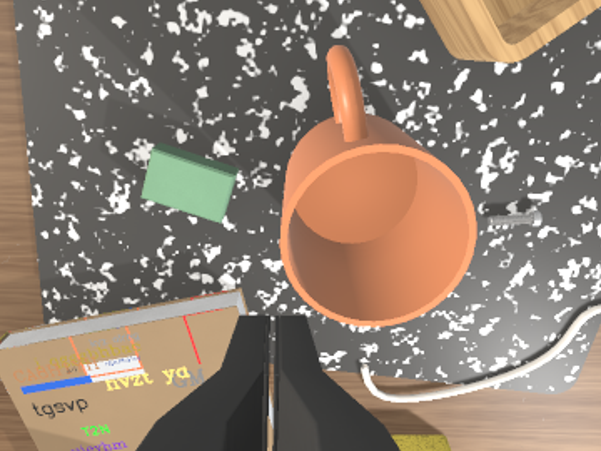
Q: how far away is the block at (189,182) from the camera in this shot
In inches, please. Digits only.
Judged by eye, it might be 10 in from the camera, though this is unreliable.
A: 11
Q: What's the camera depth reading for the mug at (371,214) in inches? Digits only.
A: 12
